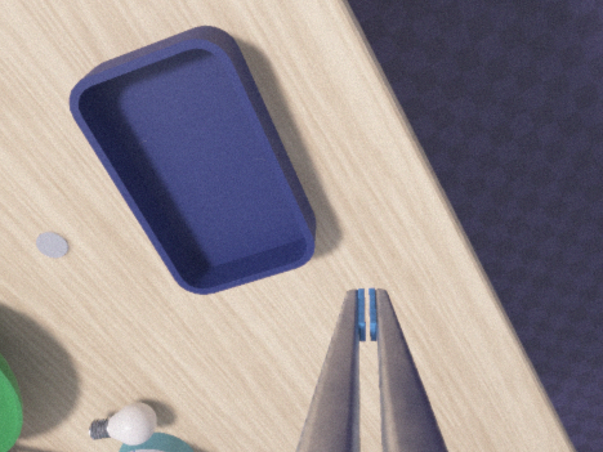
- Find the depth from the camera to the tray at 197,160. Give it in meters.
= 0.334
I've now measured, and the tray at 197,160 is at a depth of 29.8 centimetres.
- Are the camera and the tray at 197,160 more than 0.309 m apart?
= No.
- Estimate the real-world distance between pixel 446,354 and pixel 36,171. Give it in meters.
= 0.249
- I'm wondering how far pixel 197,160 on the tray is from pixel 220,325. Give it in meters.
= 0.108
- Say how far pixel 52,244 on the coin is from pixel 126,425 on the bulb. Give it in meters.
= 0.122
